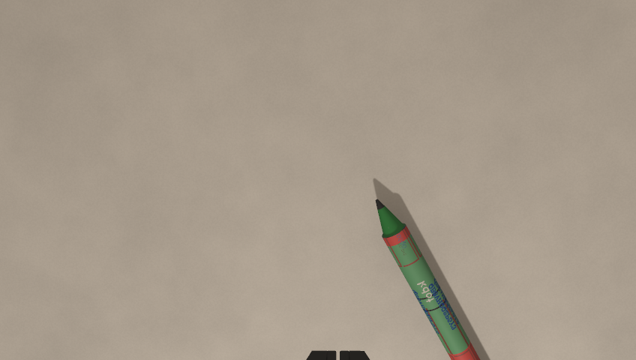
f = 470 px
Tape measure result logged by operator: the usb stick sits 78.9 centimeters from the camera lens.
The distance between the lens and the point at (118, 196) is 21.8 centimeters.
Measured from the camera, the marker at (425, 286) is 21.2 centimeters away.
